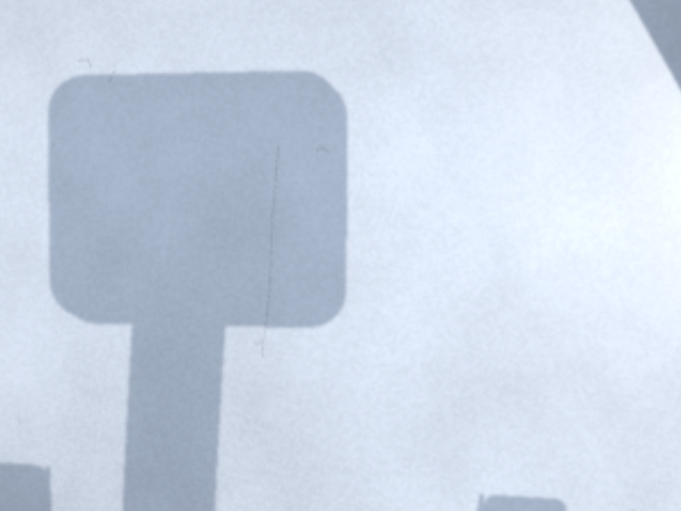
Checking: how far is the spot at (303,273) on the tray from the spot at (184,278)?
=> Roughly 21 mm in a straight line.
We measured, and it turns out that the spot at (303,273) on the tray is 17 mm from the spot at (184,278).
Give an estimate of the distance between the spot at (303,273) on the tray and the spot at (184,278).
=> 17 mm
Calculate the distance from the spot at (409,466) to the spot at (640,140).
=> 53 mm
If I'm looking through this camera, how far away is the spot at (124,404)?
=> That's 163 mm.
